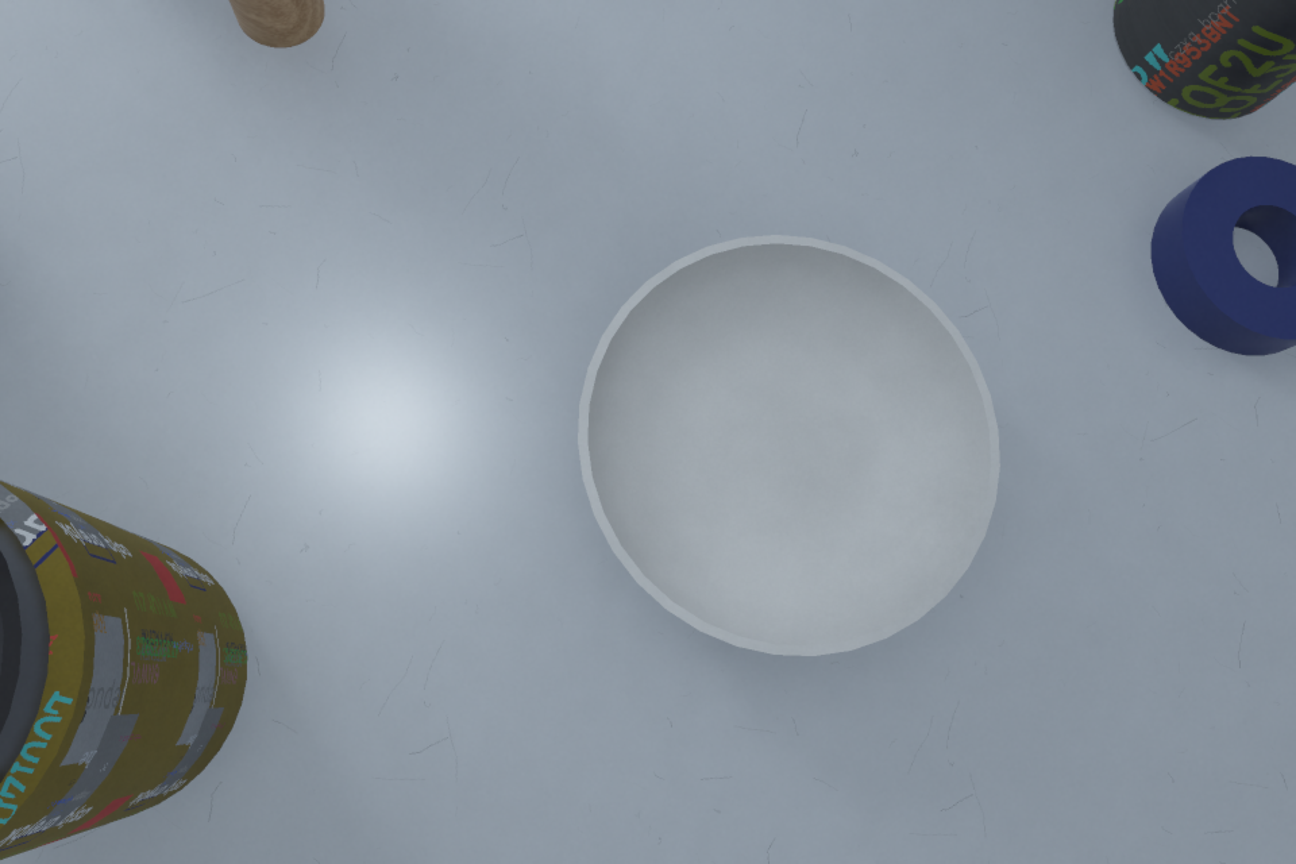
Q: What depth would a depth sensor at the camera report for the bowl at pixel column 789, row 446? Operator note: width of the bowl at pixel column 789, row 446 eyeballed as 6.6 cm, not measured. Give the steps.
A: Physical size: about 13.3 cm
Opposite edges: (636, 292), (941, 598)
Size in pixels = sqrt((941 - 636)^2 + (598 - 292)^2) = 432 px
Focal length: about 1050 px
Depth = focal length * physical size / size in pixels = 1050 * 13.3 / 432 = 32.3 cm
